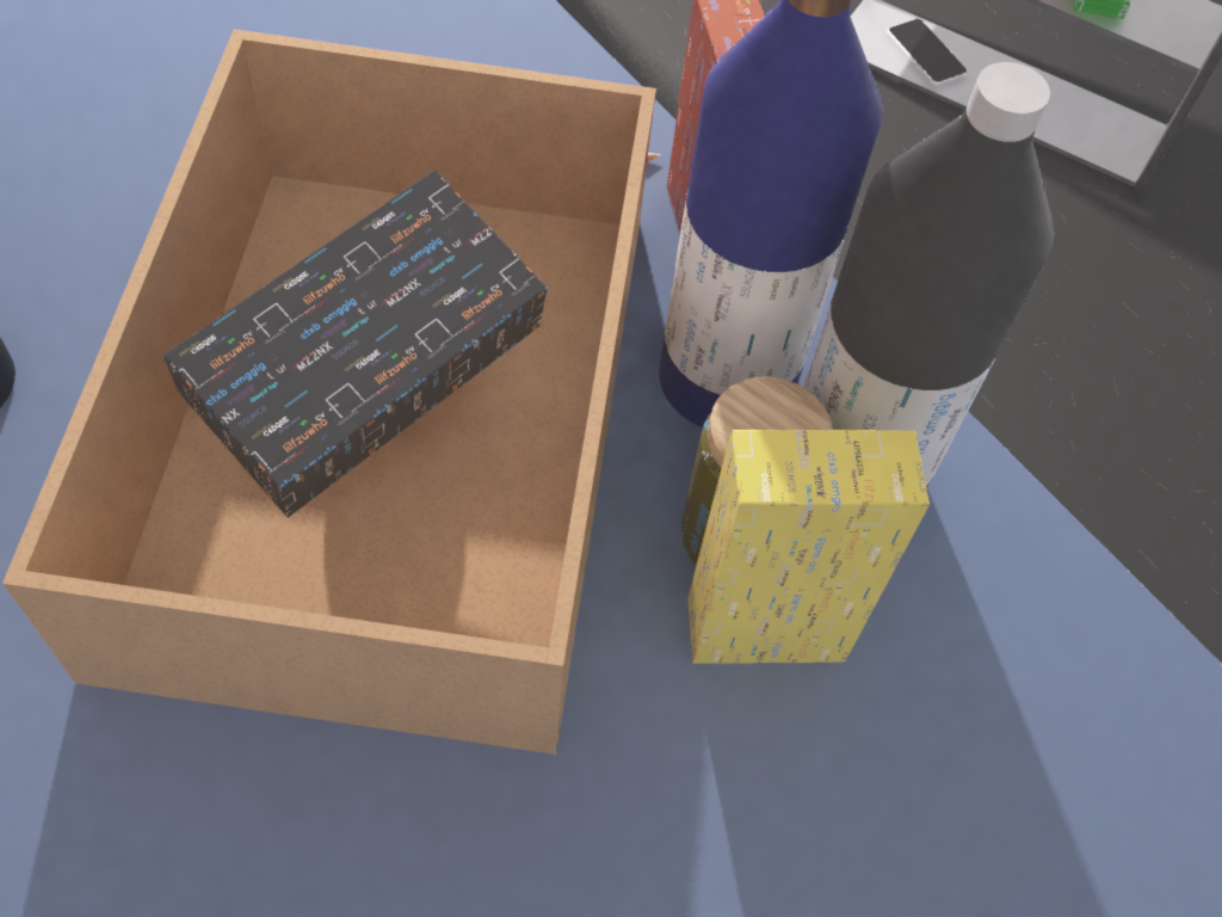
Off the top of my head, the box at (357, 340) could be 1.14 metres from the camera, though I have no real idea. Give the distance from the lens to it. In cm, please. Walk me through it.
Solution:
Real span ≈ 10.1 cm
Endpoints: (302, 261), (420, 416)
Apparent span = √((420 − 302)² + (416 − 261)²) = 195 px
Focal length ≈ 1330 px
Distance from the camera = focal length × real span ÷ apparent span = 1330 × 10.1 ÷ 195 = 68.9 cm
